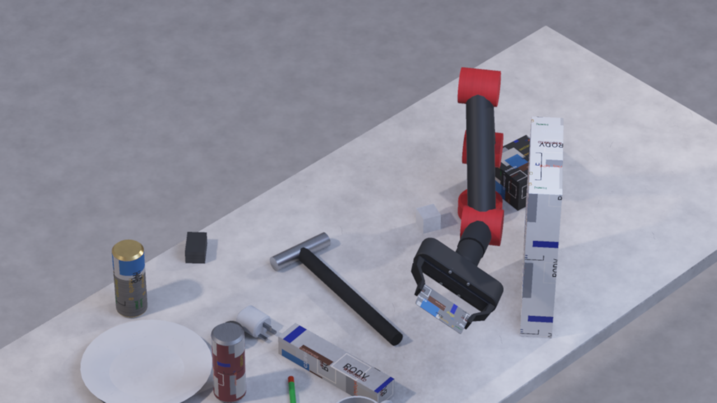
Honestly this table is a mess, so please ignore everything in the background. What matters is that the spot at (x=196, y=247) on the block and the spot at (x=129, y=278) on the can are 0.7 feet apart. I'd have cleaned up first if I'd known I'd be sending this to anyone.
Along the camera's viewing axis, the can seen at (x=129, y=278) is 15.1 feet out.
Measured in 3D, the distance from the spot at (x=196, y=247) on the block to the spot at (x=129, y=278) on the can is 0.7 feet.
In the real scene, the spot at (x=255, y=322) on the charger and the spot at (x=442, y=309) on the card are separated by 1.5 feet, point to point.
